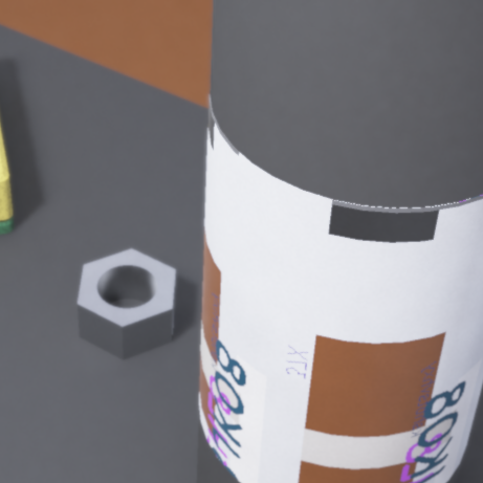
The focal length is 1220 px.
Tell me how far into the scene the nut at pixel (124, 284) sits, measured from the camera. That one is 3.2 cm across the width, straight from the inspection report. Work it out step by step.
Physical size ~ 3.2 cm (from the question)
Edges: (77, 302), (174, 305)
Size in the image = sqrt((174 - 77)**2 + (305 - 302)**2) = 97 px
Depth = focal length * physical size / size in the image = 1220 * 3.2 / 97 = 40.2 cm
